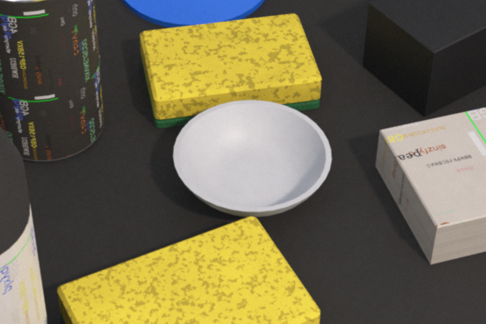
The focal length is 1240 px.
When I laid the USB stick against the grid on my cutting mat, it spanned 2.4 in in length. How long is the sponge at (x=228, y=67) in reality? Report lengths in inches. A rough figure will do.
4
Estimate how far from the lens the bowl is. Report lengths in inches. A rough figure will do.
27
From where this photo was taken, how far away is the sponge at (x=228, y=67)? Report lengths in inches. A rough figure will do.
29
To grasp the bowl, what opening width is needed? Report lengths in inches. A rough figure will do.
3
